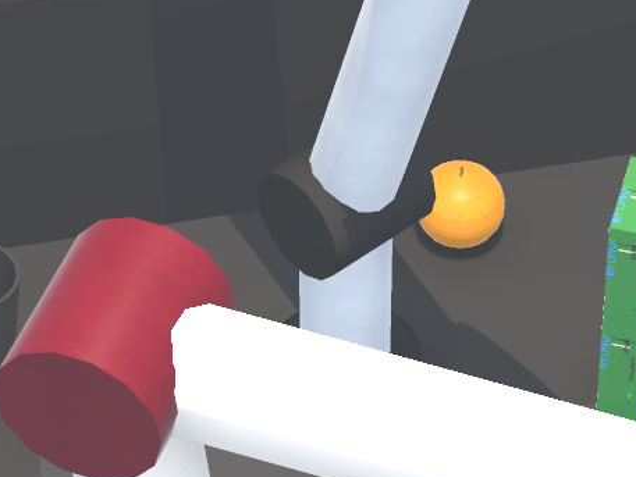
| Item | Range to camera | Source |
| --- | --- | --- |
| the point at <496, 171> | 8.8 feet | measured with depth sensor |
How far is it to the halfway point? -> 4.4 feet
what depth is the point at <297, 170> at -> 7.6 feet
